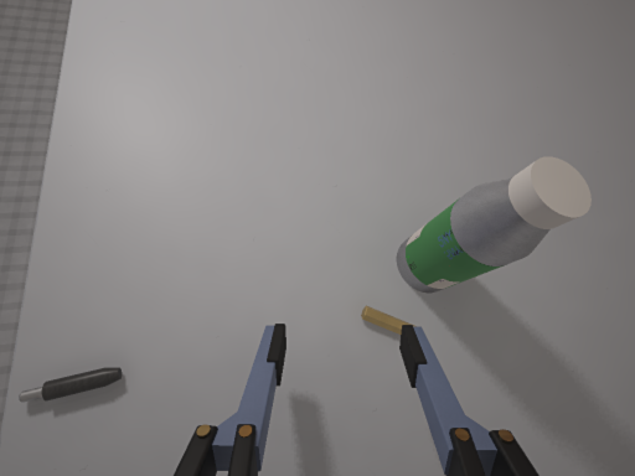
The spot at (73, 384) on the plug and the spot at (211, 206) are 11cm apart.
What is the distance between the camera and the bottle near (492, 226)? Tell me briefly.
That's 13.8cm.
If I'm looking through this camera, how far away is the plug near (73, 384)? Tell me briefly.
It's 14.6cm away.
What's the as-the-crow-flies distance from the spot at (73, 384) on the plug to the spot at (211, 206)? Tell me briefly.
Straight line: 11cm.
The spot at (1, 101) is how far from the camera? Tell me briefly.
The camera is 90.1cm from the spot at (1, 101).
